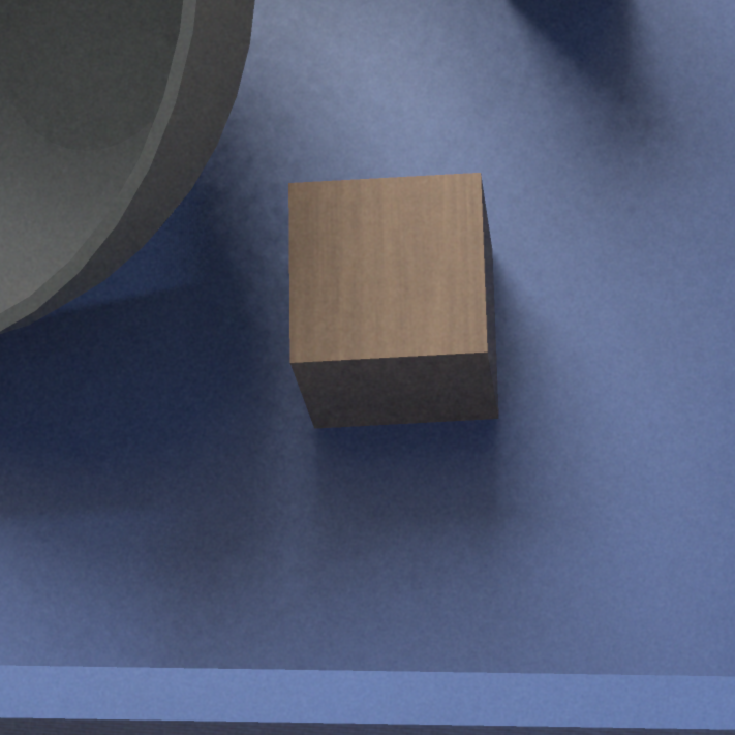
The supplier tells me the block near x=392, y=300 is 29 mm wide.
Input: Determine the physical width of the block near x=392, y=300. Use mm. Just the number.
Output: 29
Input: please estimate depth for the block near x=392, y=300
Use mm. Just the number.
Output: 372
